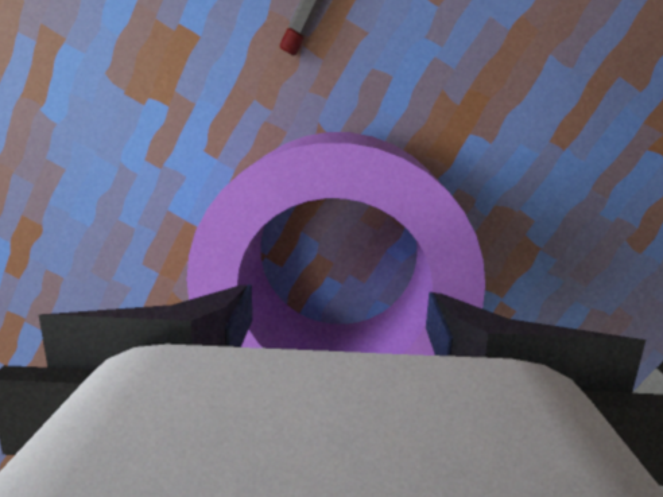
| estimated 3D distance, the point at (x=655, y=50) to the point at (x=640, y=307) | 11.8 centimeters. |
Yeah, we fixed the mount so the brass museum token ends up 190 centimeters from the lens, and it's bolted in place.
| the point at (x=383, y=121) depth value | 20.9 centimeters. |
